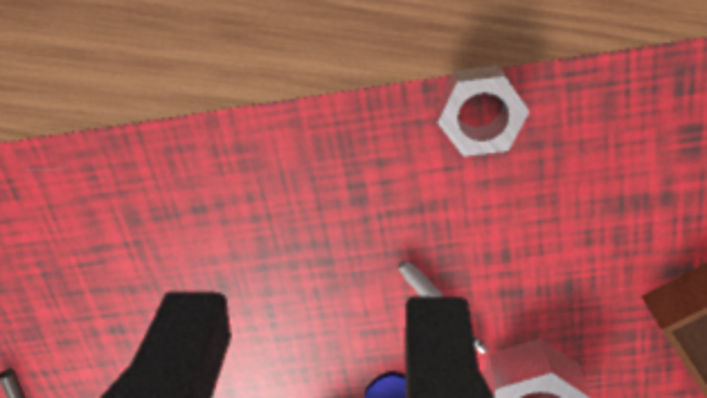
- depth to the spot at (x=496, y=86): 19.4 centimeters
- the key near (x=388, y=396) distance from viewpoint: 27.1 centimeters
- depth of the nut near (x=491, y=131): 20.8 centimeters
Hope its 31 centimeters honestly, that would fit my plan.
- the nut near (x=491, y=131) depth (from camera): 20.8 centimeters
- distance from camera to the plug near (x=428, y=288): 24.1 centimeters
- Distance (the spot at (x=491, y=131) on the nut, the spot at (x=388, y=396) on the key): 12.9 centimeters
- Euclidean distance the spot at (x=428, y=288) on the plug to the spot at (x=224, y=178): 8.8 centimeters
